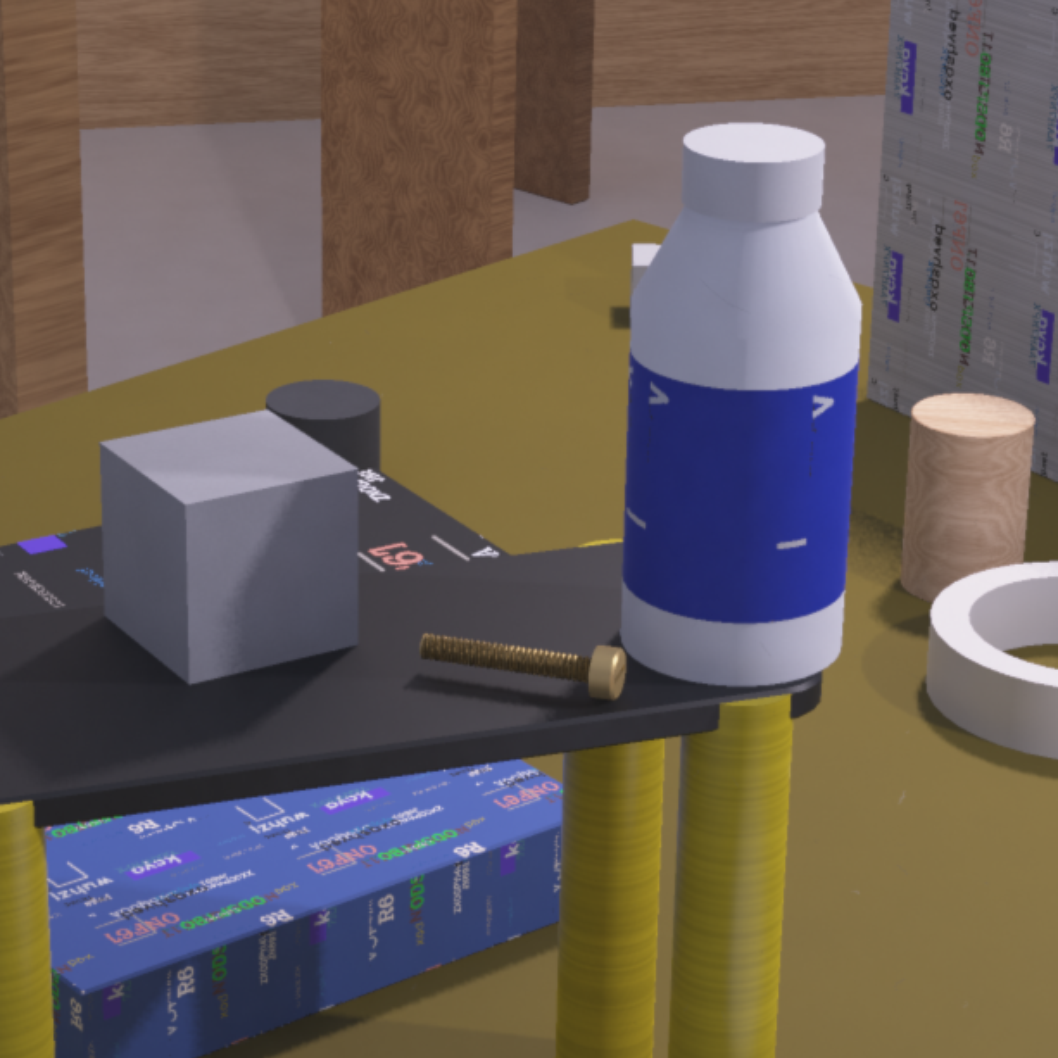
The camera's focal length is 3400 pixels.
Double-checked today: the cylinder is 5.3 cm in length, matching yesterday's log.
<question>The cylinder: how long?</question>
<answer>5.3 cm.</answer>
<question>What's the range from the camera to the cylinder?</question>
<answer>Roughly 95.3 cm.</answer>
